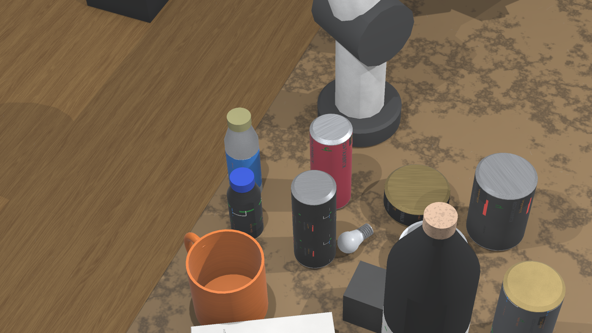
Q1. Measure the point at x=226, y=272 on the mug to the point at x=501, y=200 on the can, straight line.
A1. around 13.6 inches

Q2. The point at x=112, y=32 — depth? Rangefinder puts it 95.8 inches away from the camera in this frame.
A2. 95.8 inches

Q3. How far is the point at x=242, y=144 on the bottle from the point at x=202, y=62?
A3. around 47.6 inches

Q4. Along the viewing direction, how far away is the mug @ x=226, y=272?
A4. around 45.8 inches

